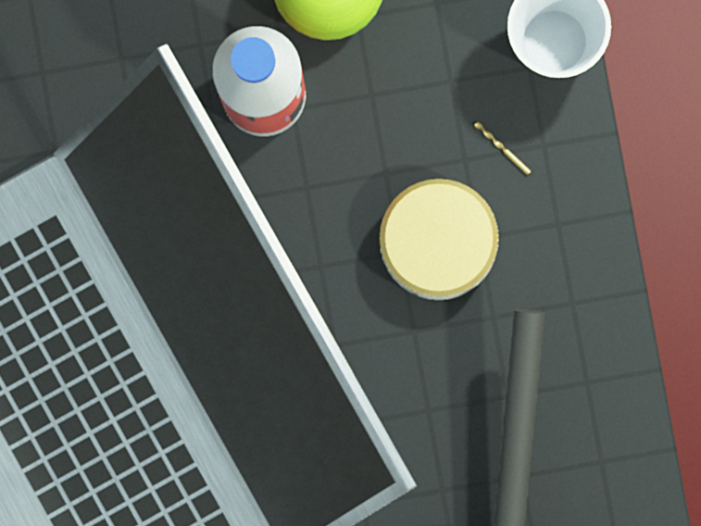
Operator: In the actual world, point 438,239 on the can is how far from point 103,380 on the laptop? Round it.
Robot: 26 centimeters.
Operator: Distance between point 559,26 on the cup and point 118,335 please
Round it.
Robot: 39 centimeters.
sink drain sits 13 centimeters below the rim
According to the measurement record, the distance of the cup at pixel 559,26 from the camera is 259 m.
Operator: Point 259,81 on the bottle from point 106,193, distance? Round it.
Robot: 18 centimeters.
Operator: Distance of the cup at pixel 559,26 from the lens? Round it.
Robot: I think there's been a mix-up: it looks like 259 centimeters, not 259 m.
